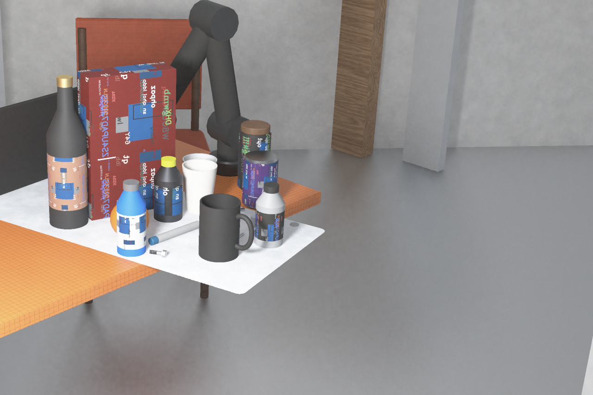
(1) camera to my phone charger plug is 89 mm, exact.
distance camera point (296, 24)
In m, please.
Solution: approximately 4.52 meters
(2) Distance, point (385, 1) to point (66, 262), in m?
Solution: approximately 2.92 meters
